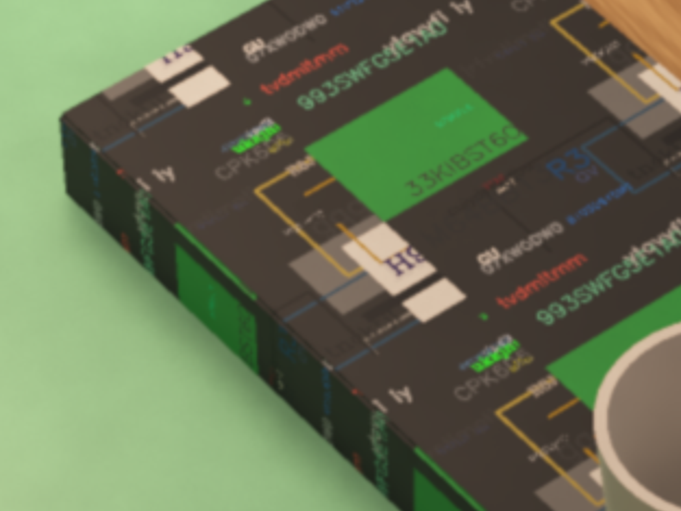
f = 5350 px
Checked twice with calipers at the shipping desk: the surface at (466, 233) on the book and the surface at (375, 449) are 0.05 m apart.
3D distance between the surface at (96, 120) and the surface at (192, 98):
0.02 m
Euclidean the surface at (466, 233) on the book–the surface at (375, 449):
0.05 m
